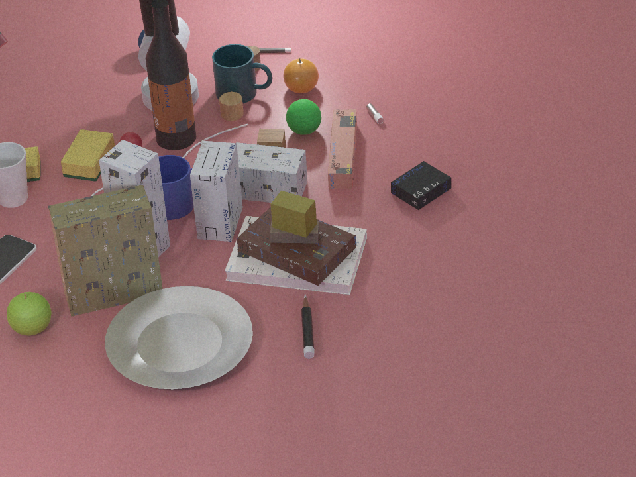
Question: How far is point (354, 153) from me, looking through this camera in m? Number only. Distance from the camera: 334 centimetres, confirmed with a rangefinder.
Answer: 3.34

